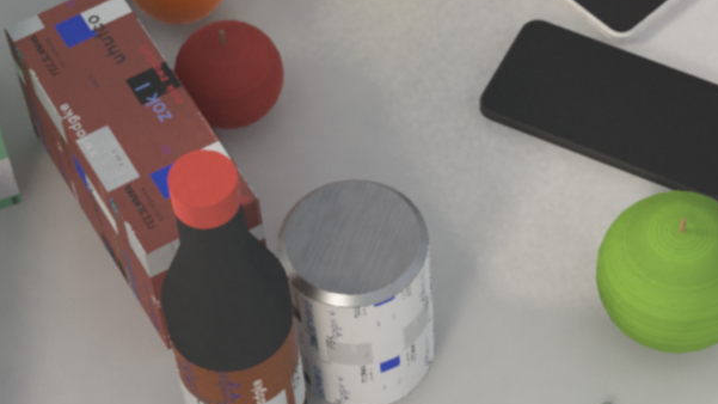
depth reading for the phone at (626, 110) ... 127 centimetres
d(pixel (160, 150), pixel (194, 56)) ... 10.1 centimetres
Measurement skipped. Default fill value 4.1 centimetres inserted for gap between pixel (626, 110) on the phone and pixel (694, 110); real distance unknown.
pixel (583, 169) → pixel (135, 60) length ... 25.4 centimetres
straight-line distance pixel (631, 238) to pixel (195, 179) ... 26.4 centimetres
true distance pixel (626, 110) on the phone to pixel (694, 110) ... 3.8 centimetres
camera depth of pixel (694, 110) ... 126.7 centimetres
